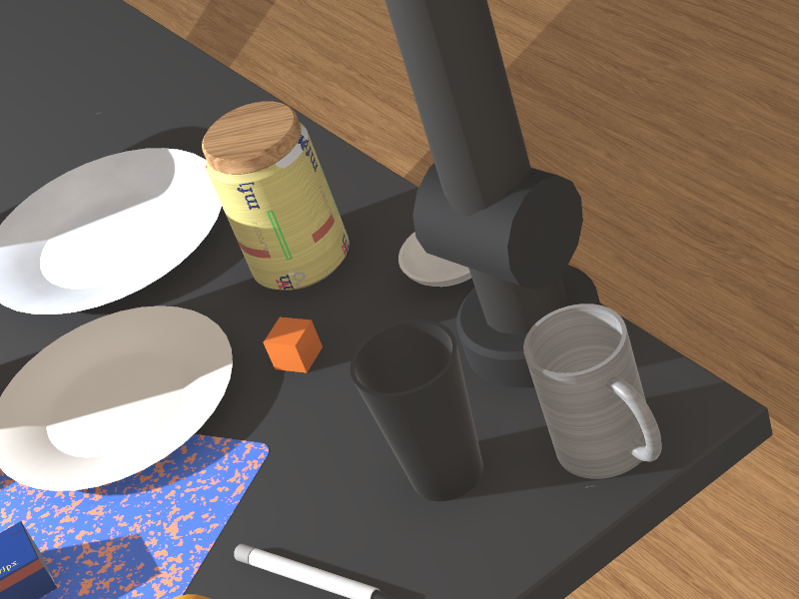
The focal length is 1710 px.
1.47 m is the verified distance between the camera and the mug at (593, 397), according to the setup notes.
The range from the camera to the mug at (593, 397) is 1.47 m.
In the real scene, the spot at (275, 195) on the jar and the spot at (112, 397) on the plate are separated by 0.277 m, point to point.
